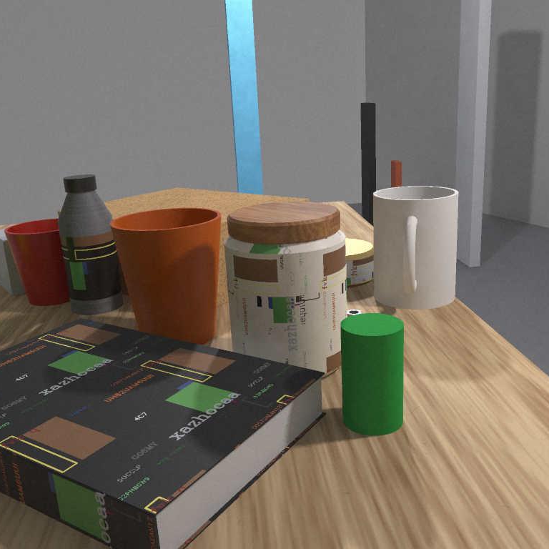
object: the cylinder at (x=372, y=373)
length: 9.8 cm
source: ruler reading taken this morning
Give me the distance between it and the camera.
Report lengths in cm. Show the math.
True span = 9.8 cm (from the question)
Opposite edges: (372, 313), (372, 435)
Apparent span = 435 - 313 = 122 px
Focal length: about 620 px
Distance = focal length * true span / apparent span = 620 * 9.8 / 122 = 49.8 cm
